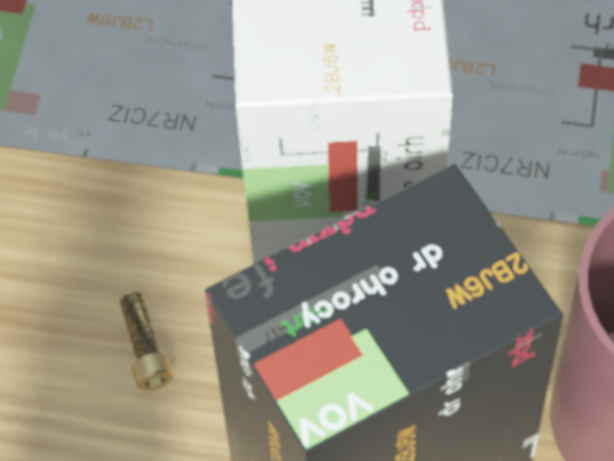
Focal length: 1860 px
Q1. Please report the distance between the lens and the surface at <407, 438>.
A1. Looks like 57.9 centimetres.

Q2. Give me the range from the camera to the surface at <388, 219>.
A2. The depth is 58.1 centimetres.

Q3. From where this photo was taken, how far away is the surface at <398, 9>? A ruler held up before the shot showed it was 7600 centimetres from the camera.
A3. It looks closer to 59.3 centimetres, so I'd double-check that 7600 centimetres.

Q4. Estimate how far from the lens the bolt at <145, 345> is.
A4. 74.4 centimetres from the camera.

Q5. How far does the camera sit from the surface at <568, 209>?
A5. Around 163.1 centimetres.

